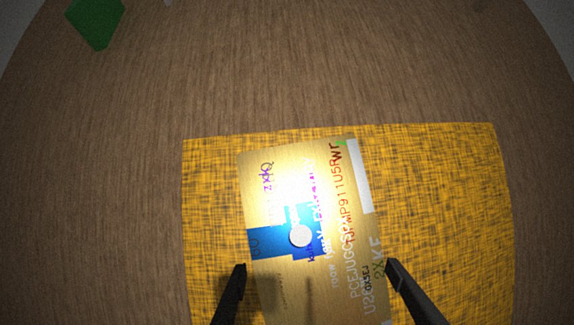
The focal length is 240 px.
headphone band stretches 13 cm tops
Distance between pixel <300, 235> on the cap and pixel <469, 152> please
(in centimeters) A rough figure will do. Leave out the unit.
44
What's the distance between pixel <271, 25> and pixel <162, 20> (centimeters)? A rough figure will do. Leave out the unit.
91
